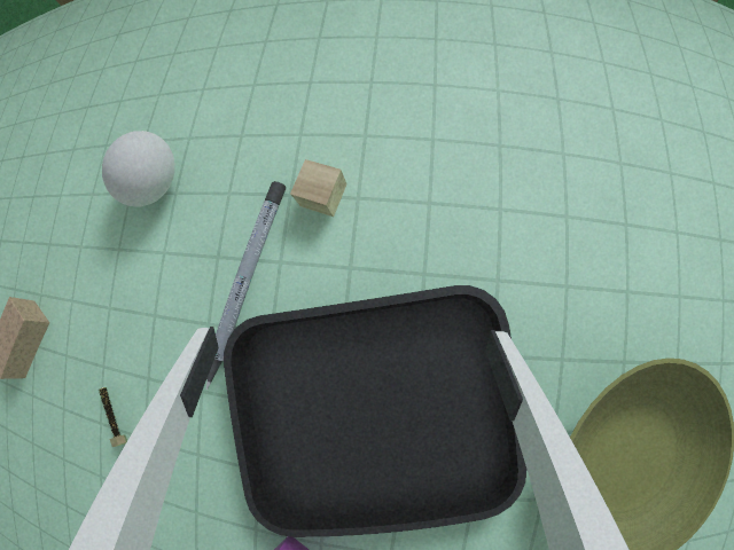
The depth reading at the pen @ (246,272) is 259 mm.
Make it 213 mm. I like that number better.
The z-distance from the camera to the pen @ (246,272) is 259 mm.
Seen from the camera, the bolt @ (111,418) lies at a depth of 255 mm.
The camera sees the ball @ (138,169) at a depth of 239 mm.
